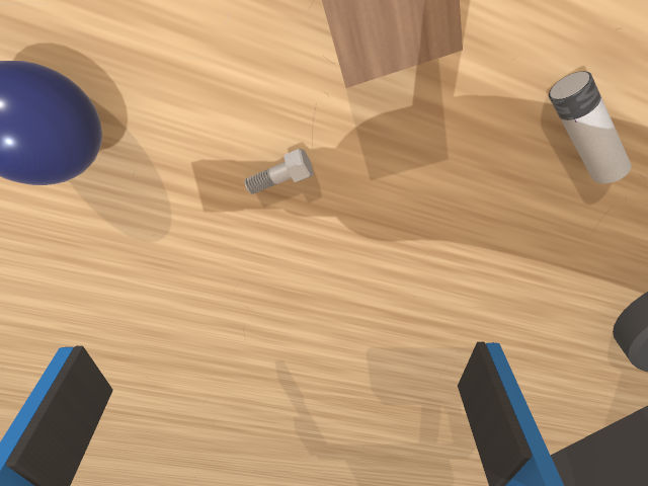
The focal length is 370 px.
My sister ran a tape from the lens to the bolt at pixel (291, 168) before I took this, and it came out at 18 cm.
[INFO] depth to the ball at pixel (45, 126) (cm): 14
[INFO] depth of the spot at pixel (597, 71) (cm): 16
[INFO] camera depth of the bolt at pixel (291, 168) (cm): 18
